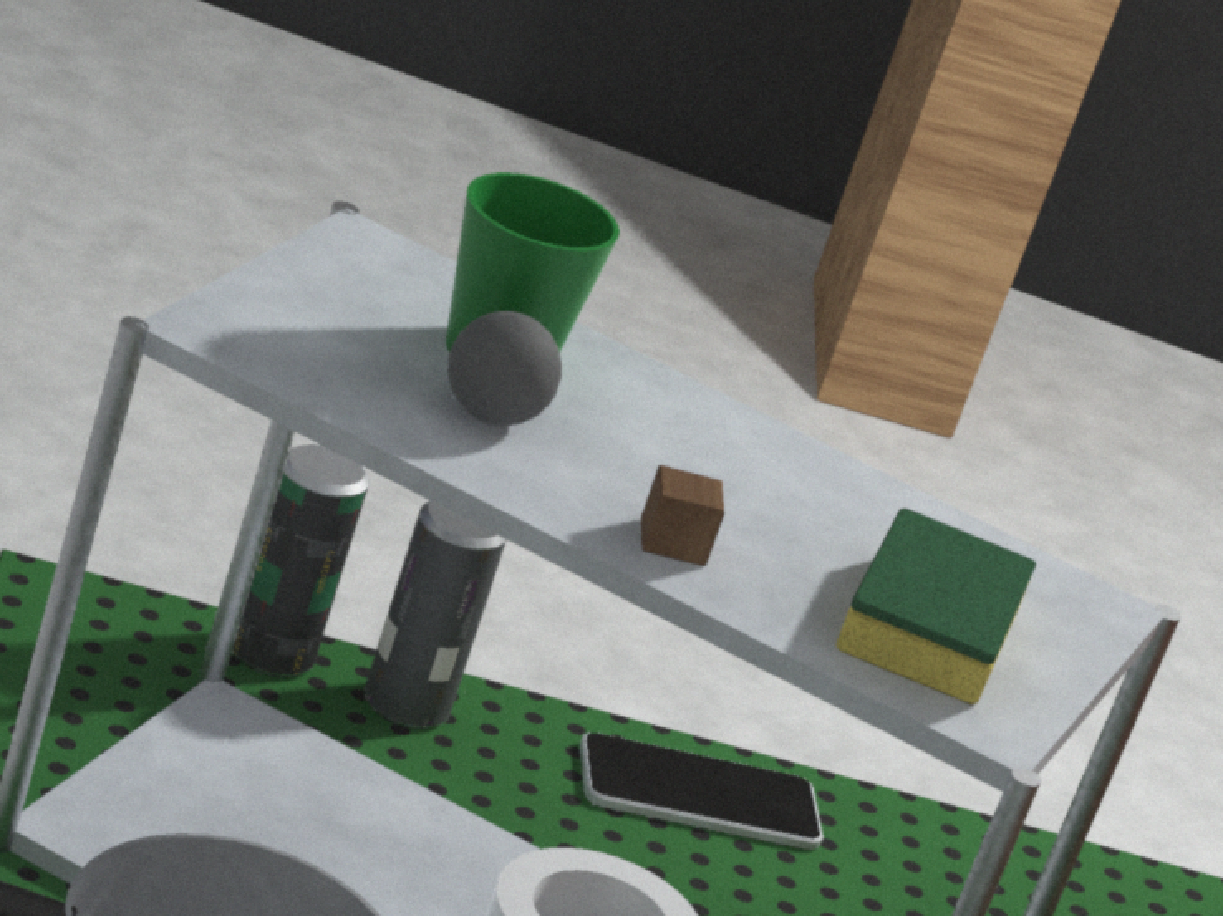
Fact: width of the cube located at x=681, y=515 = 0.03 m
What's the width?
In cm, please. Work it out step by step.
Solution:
Physical size ≈ 3.0 cm (from the question)
Answer: 3.0 cm
